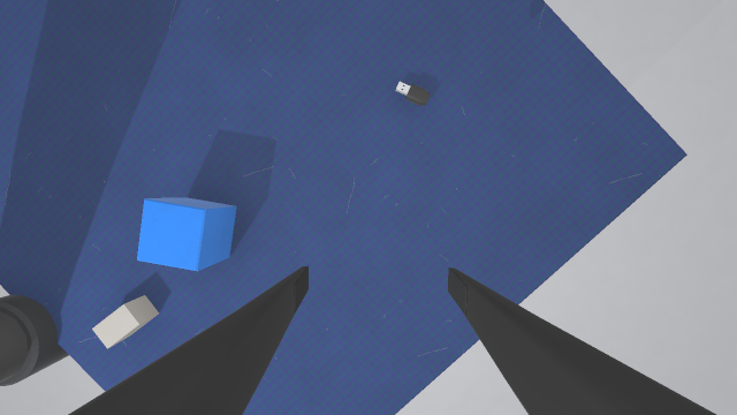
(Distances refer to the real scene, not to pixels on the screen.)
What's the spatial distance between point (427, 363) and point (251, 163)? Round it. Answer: 28 centimeters.
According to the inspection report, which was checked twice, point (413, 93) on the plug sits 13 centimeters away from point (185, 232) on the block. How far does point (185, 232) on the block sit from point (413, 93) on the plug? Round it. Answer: 13 centimeters.
